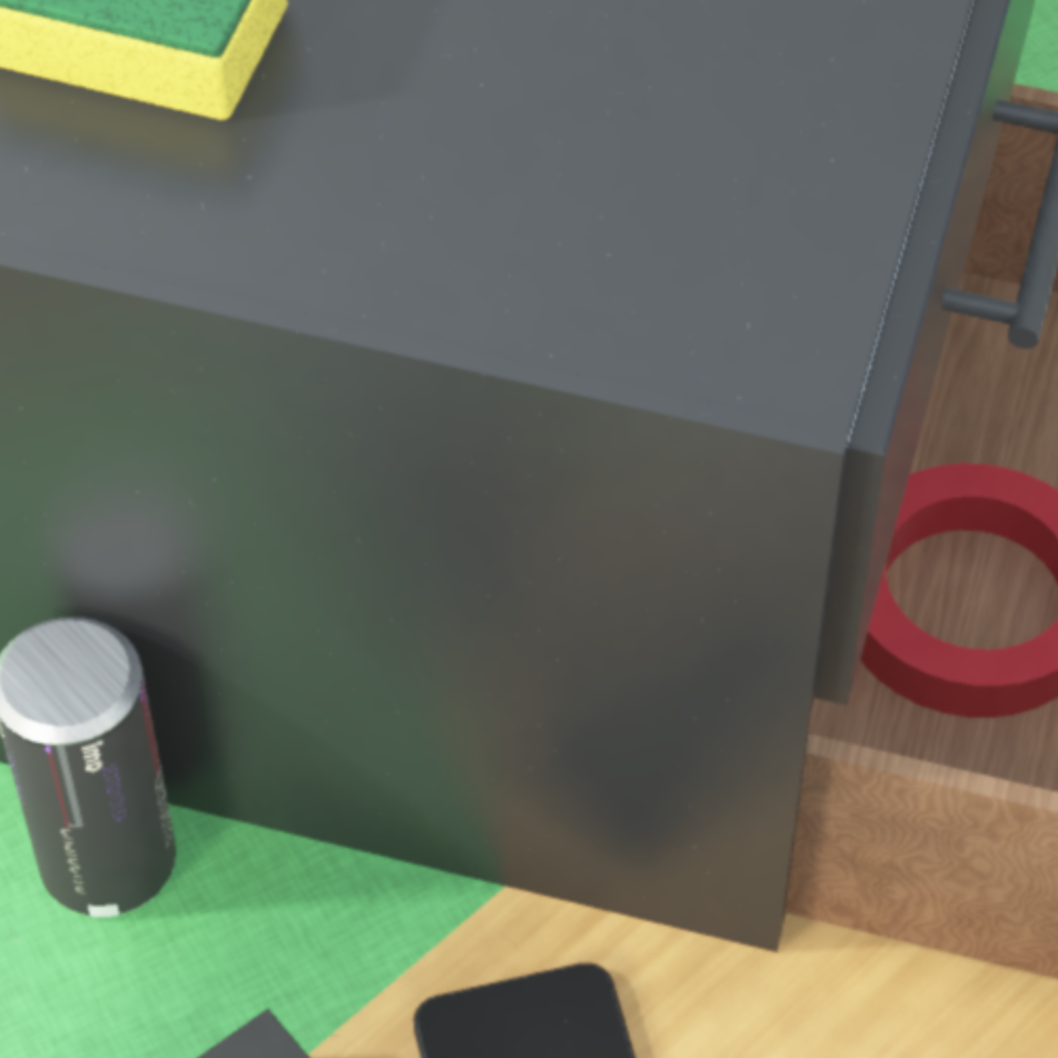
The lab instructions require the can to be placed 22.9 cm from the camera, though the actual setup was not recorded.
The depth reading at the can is 108.2 cm.
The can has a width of 5.1 cm.
